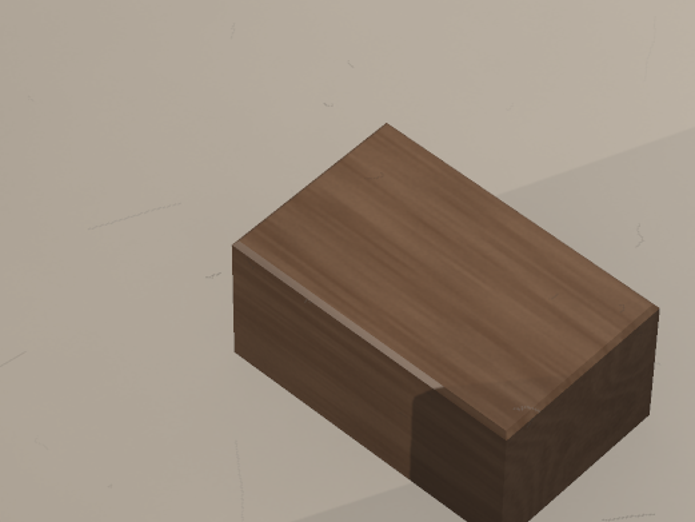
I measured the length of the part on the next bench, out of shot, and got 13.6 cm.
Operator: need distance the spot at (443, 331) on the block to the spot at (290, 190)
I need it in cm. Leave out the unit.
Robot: 7.8
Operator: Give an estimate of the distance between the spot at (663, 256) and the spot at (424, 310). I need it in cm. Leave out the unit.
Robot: 7.2
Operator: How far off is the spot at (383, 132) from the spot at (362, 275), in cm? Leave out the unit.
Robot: 3.6
